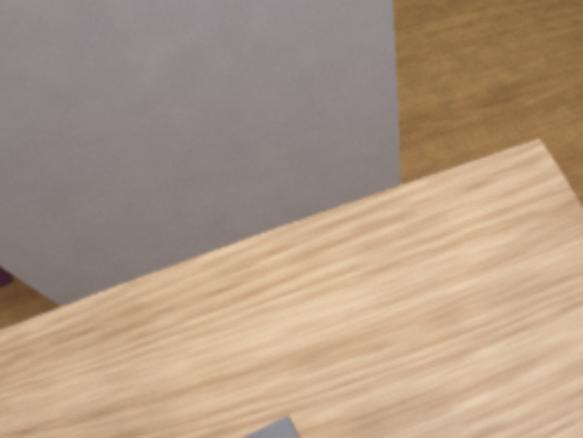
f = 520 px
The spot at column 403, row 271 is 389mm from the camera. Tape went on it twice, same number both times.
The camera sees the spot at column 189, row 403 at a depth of 371mm.
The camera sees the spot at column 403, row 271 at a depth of 389mm.
